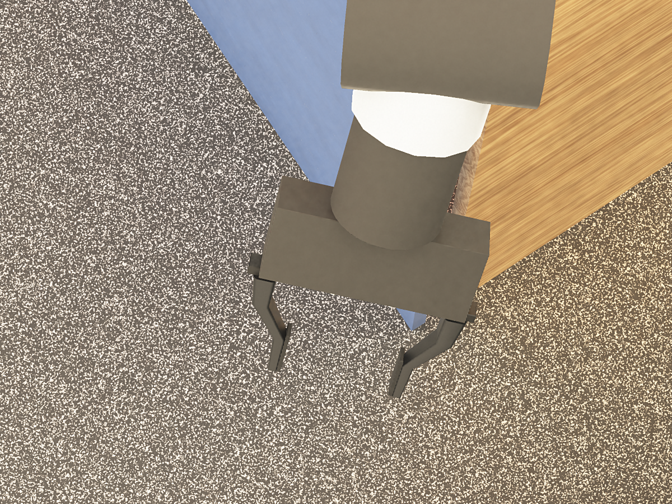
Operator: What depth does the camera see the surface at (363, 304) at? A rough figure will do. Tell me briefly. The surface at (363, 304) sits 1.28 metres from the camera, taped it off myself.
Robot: 1.28 metres from the camera.
